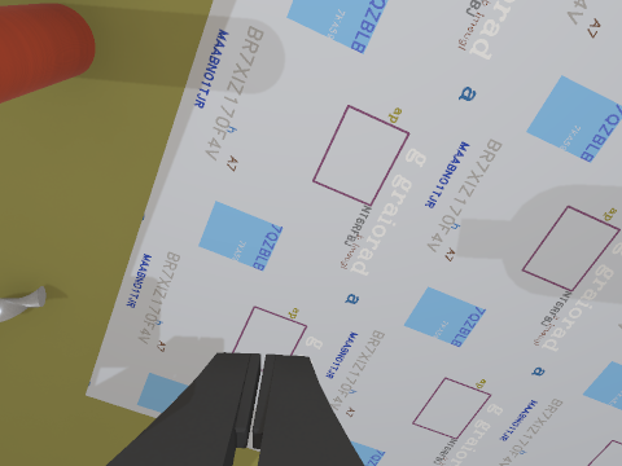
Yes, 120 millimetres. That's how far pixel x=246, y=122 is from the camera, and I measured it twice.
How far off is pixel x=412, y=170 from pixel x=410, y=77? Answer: 22 millimetres
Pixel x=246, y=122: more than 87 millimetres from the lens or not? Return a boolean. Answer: true
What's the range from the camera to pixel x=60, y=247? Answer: 136 millimetres
